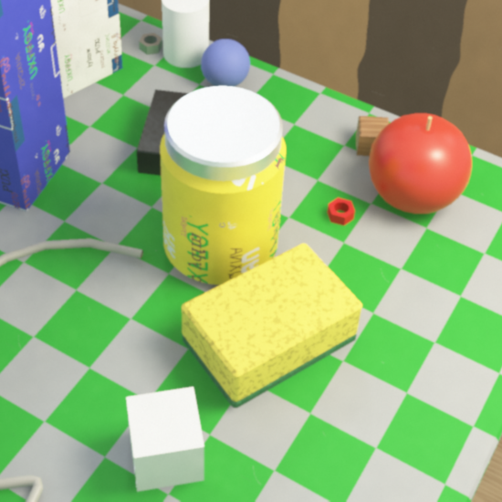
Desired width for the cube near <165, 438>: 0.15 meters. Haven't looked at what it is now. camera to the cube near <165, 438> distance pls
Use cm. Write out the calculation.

Physical span: about 3.6 cm
Edges: (132, 444), (201, 433)
Span in pixels = sqrt((201 - 132)^2 + (444 - 433)^2) = 70 px
Focal length: about 1000 px
Distance from the camera = focal length * physical span / span in pixels = 1000 * 3.6 / 70 = 51.4 cm
